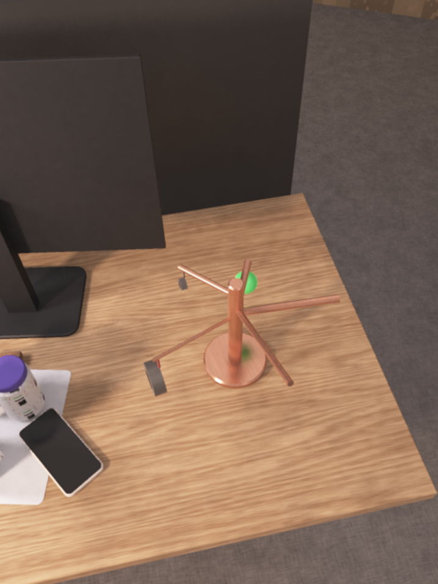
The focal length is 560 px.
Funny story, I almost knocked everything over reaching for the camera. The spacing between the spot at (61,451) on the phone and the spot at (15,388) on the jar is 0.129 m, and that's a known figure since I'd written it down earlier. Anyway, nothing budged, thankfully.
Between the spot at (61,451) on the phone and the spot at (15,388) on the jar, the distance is 0.129 m.
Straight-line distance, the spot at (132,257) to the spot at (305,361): 0.417 m.
